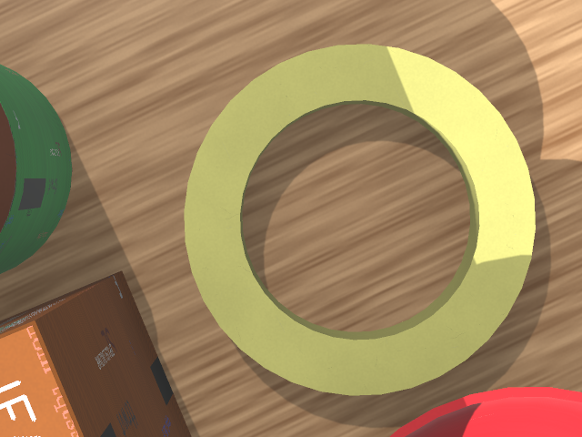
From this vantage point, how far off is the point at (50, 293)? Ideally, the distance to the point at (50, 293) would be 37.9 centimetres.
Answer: 49.7 centimetres
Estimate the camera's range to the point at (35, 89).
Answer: 48 centimetres
